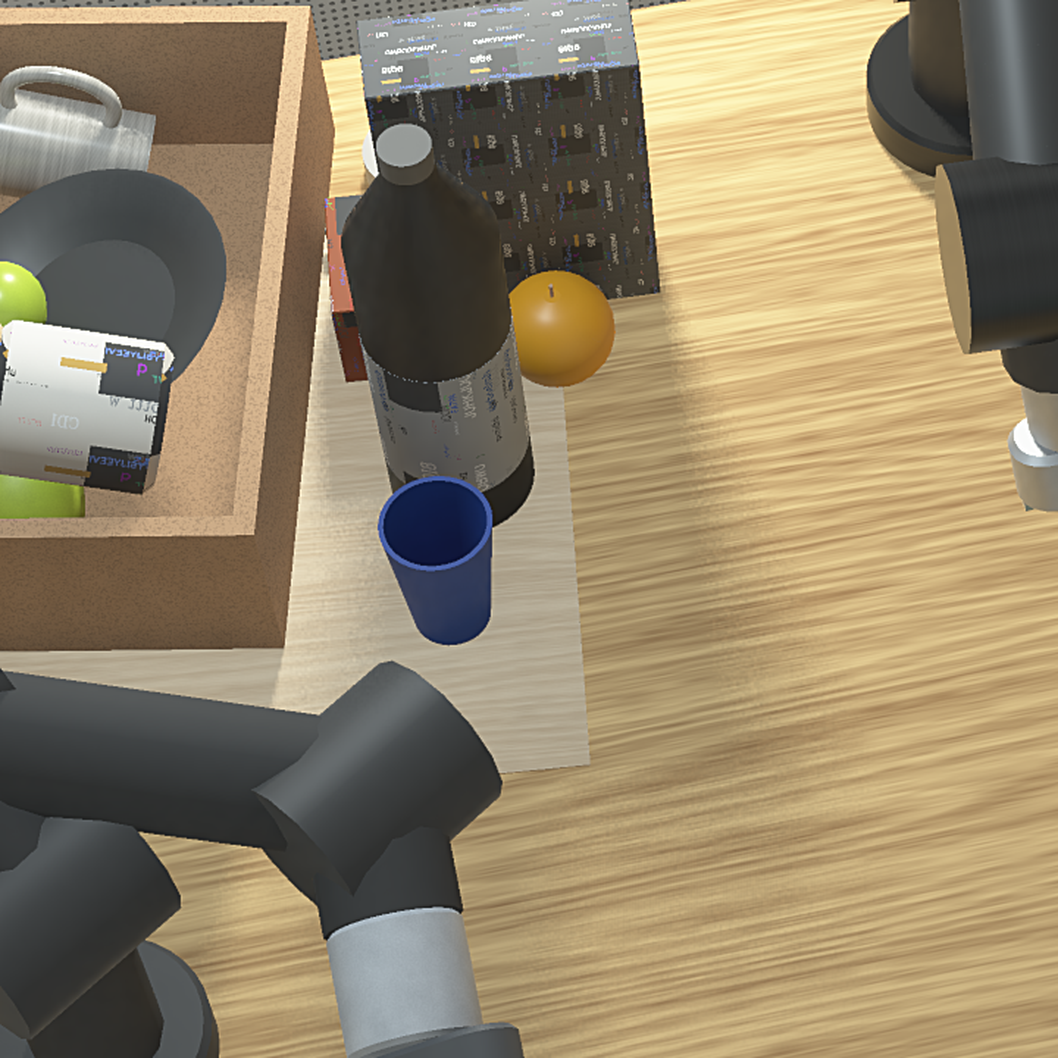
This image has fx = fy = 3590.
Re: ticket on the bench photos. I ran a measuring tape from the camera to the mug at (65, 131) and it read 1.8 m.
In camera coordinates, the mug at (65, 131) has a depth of 1.8 m.
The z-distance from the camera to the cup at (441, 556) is 1.7 m.
